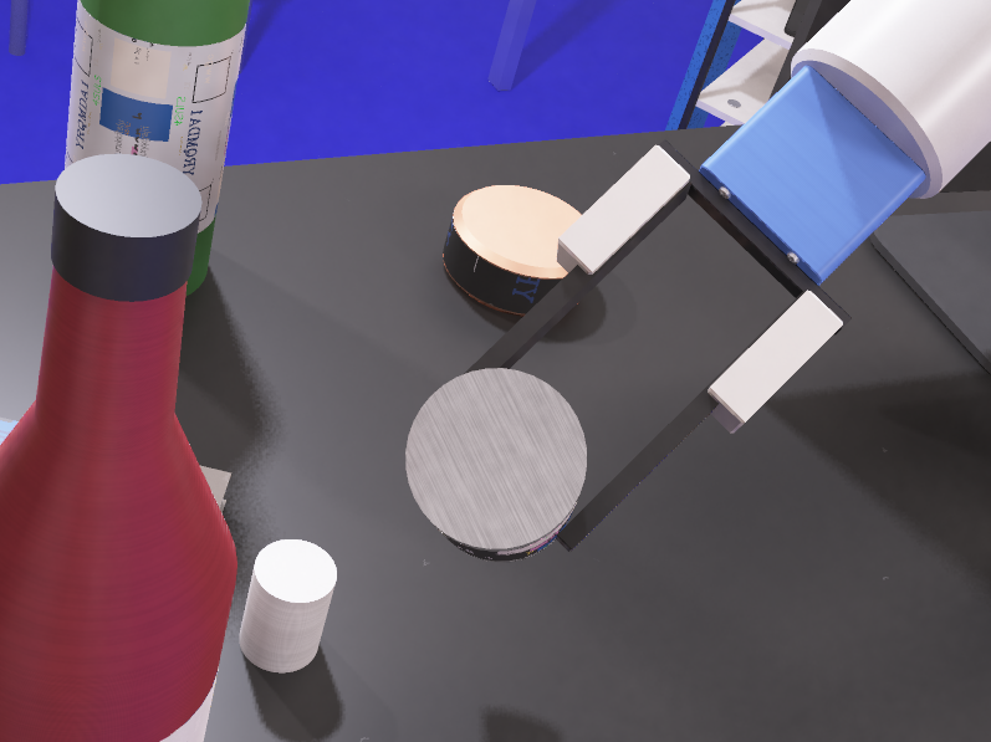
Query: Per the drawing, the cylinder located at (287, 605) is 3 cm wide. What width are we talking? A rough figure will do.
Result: 3 cm
